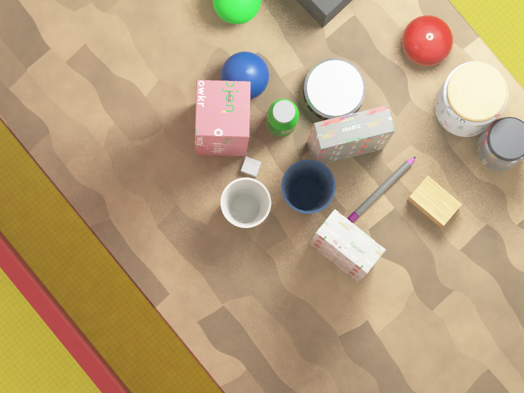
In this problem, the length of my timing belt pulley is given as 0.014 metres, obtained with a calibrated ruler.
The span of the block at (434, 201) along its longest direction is 0.06 metres.
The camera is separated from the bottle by 3.12 metres.
